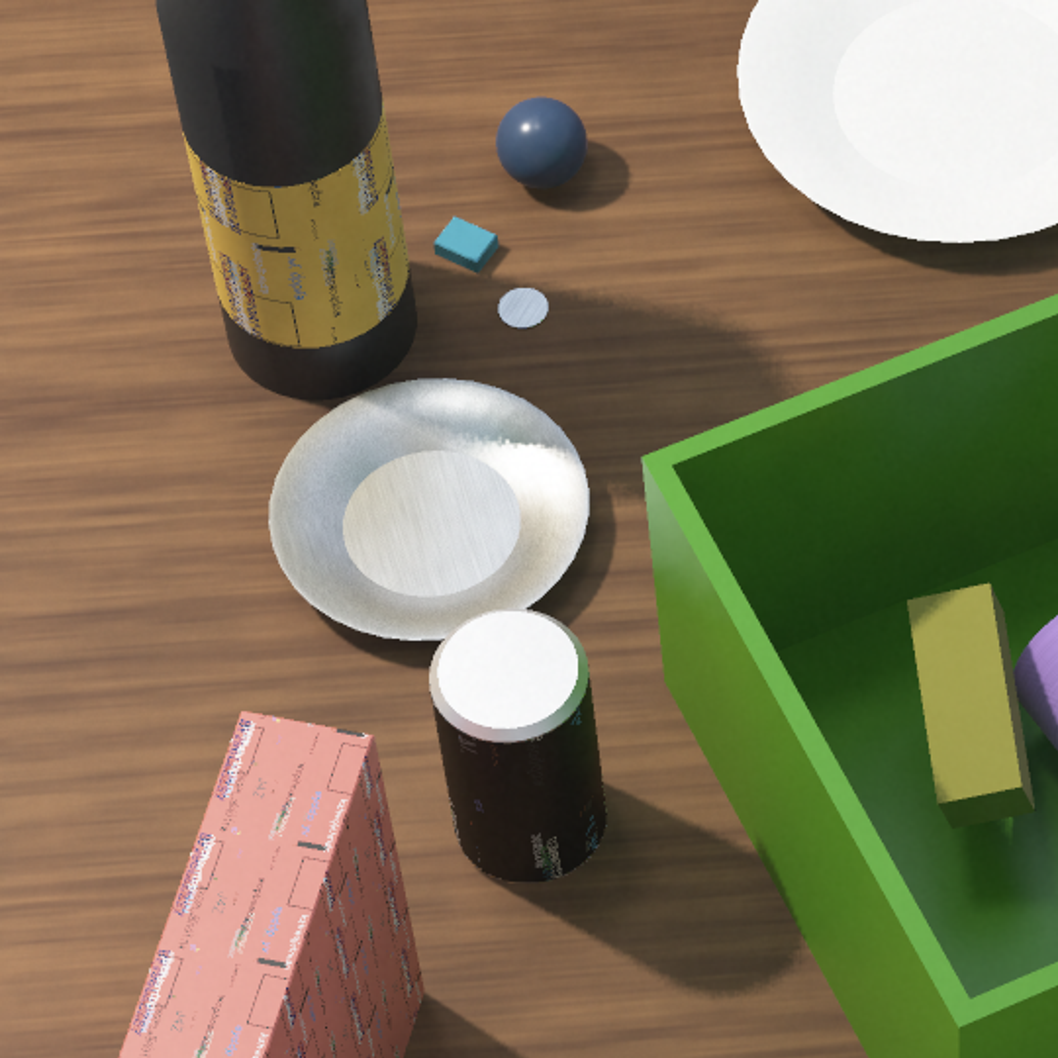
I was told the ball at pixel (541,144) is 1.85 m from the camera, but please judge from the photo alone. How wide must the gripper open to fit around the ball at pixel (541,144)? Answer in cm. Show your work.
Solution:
Depth ~ 232.0 cm
Opposite edges: (496, 143), (586, 143)
Span in the image = 586 - 496 = 90 px
Focal length ~ 4980 px
True span = depth * span in the image / focal length = 232.0 * 90 / 4980 = 4.2 cm
